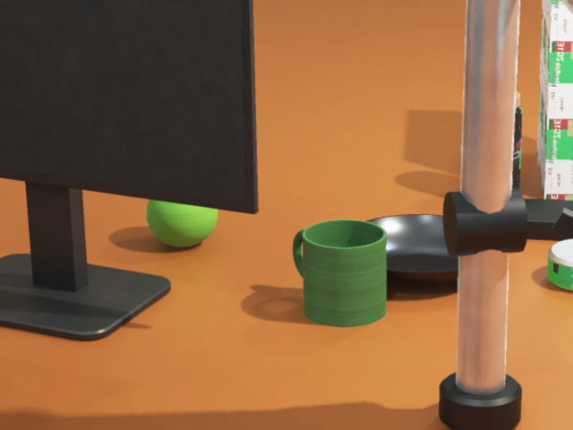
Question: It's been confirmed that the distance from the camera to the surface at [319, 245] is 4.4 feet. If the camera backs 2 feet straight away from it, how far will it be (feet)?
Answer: That would be 6.4 feet.

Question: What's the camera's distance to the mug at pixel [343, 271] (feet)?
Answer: 4.4 feet.

